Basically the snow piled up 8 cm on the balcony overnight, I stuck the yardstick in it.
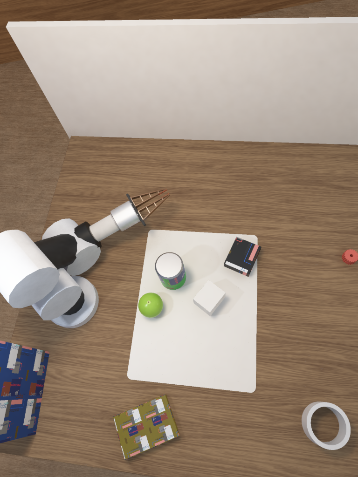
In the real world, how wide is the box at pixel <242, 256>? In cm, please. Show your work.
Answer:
Depth ≈ 96.2 cm
Edge pixels: (229, 250), (254, 261)
Size in pixels = sqrt((254 - 229)^2 + (261 - 250)^2) = 27 px
Focal length ≈ 340 px
True size = depth * size in pixels / focal length = 96.2 * 27 / 340 = 7.6 cm
